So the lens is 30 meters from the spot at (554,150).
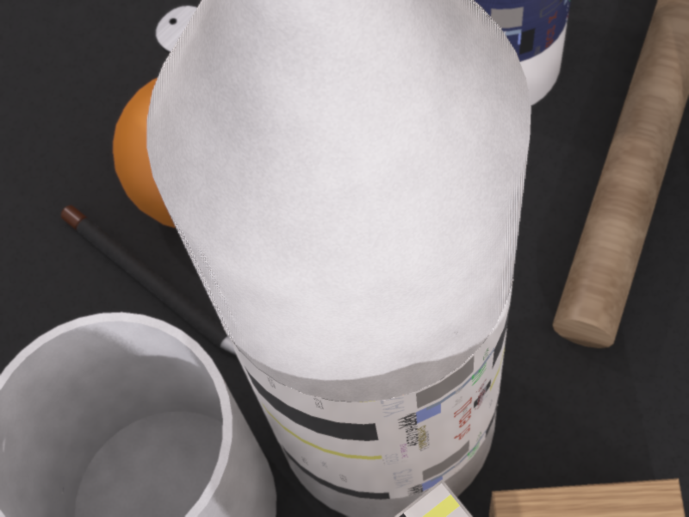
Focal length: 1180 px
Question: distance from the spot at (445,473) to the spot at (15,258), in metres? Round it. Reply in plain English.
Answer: Straight line: 0.22 meters.

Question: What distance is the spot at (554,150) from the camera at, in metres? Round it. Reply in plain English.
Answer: About 0.52 meters, going by the photo. Is 30 meters a typo?

